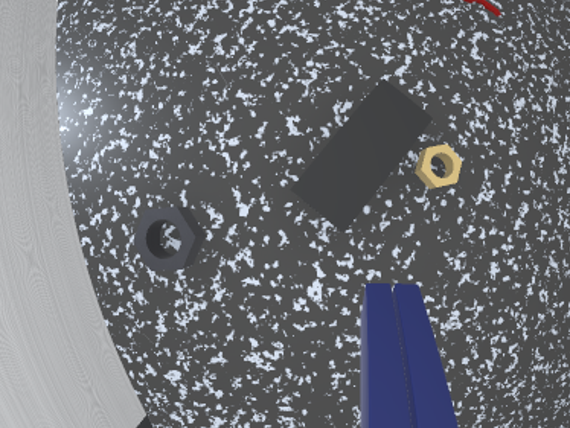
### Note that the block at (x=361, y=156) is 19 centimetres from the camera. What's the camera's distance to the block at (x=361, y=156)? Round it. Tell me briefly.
According to the information above, 19 centimetres.

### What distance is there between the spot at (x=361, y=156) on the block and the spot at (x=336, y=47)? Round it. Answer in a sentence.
It comes to 9 centimetres.

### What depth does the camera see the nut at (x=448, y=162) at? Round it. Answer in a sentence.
It's 20 centimetres away.

